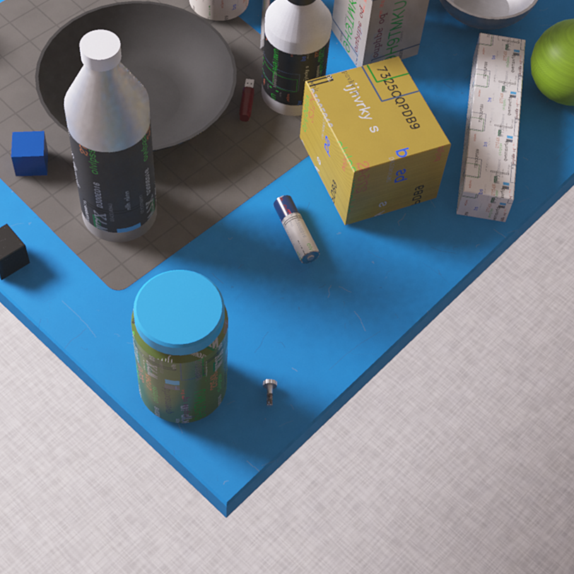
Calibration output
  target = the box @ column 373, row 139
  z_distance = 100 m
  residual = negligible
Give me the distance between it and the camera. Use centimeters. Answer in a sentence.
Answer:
I think there's been a mix-up: it looks like 99.9 centimeters, not 100 m.
